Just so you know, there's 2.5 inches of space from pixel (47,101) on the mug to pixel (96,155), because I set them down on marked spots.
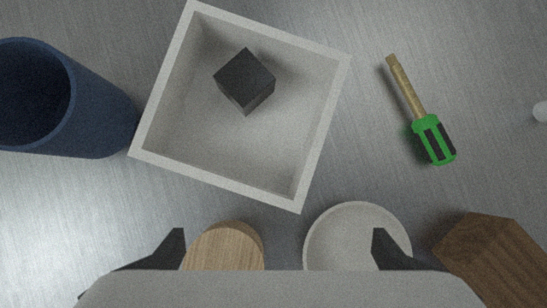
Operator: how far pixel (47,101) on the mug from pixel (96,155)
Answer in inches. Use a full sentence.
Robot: As the crow flies, pixel (47,101) on the mug to pixel (96,155) is 2.5 inches.
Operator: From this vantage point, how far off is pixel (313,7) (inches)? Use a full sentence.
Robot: Along the camera's viewing axis, pixel (313,7) is 10.9 inches out.
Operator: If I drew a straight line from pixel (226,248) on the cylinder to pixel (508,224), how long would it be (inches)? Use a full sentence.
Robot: Measured in 3D, the distance from pixel (226,248) on the cylinder to pixel (508,224) is 8.6 inches.
